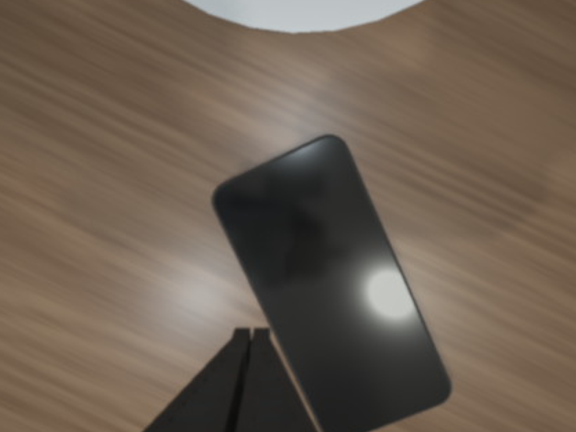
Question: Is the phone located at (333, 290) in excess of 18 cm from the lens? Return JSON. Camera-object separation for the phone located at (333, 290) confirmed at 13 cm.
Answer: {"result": false}

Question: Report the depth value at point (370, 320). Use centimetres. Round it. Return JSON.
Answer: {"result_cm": 13}

